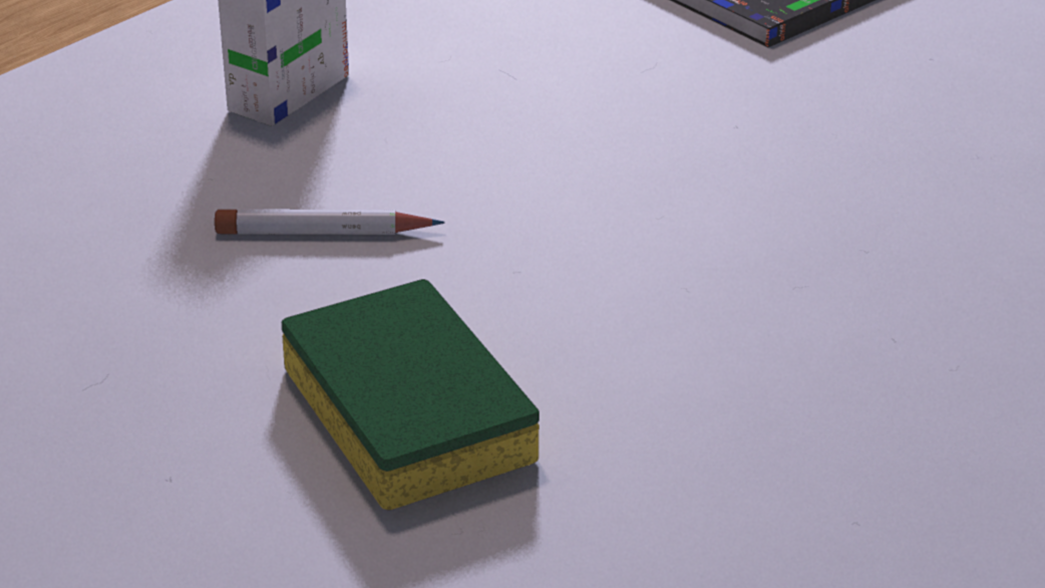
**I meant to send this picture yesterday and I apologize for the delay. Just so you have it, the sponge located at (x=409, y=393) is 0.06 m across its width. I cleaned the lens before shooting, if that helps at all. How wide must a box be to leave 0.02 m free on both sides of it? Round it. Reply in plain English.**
That would be 0.1 m.

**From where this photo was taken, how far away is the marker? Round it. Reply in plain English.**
Seen from the camera, the marker lies at a depth of 0.76 m.

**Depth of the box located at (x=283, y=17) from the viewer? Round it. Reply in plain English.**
Along the camera's viewing axis, the box located at (x=283, y=17) is 0.82 m out.

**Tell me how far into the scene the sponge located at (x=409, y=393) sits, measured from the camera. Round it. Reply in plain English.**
The sponge located at (x=409, y=393) sits 0.65 m from the camera.

